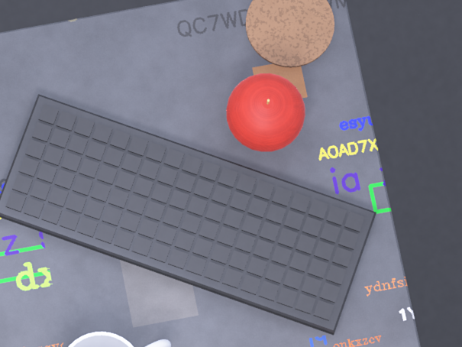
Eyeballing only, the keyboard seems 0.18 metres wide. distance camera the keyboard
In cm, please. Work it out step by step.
Actual span ≈ 13.1 cm
Edges: (163, 275), (206, 153)
Apparent span = √((206 - 163)² + (275 - 153)²) = 129 px
Focal length ≈ 3030 px
Depth = focal length · actual span / apparent span = 3030 · 13.1 / 129 = 307.7 cm
